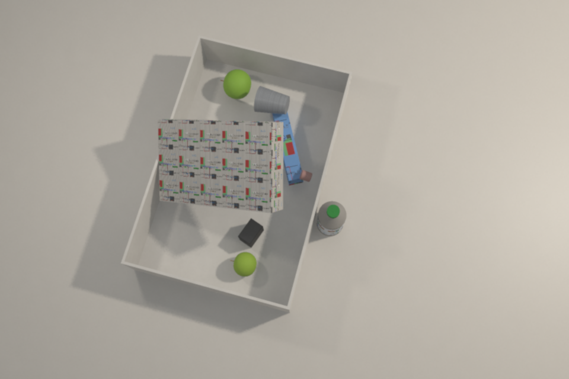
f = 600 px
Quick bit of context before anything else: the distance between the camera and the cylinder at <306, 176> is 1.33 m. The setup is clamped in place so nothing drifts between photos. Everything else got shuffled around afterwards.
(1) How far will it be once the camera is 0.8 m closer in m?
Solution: 0.53 m
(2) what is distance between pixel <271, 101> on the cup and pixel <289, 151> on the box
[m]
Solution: 0.12 m
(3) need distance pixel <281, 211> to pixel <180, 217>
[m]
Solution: 0.23 m
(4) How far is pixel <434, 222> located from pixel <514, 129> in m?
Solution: 0.3 m
